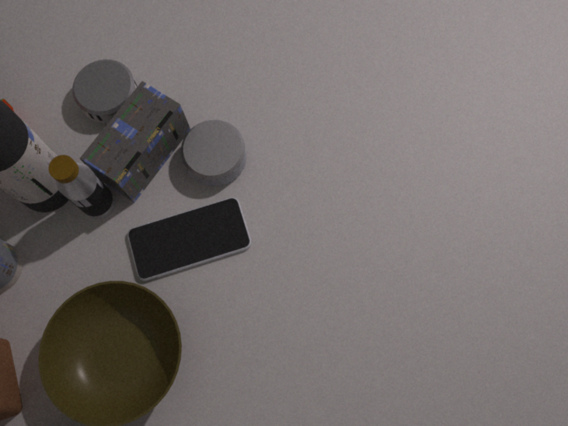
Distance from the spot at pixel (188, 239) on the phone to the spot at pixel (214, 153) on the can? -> Between the spot at pixel (214, 153) on the can and the spot at pixel (188, 239) on the phone, the distance is 4.6 inches.
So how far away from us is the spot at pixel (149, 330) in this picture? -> The depth of the spot at pixel (149, 330) is 30.8 inches.
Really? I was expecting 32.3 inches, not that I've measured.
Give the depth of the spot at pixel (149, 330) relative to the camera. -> The spot at pixel (149, 330) is at a depth of 30.8 inches.
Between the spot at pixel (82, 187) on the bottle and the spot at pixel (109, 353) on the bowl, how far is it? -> The straight-line distance between the spot at pixel (109, 353) on the bowl and the spot at pixel (82, 187) on the bottle is 8.3 inches.
